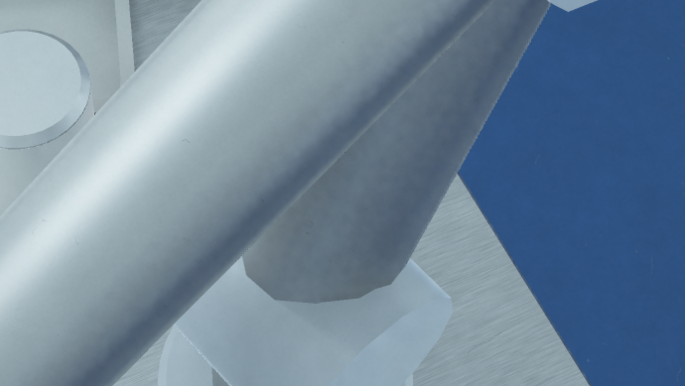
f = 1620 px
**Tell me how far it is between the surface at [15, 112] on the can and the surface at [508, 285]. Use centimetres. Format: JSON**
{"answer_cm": 27.3}

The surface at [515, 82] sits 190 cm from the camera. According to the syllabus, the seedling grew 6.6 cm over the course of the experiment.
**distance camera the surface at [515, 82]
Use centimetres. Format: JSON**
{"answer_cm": 190}

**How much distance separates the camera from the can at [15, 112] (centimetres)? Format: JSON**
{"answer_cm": 68.4}

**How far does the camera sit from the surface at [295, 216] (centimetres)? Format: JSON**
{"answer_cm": 58.3}

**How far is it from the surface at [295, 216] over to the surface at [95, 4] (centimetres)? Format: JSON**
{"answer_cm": 31}

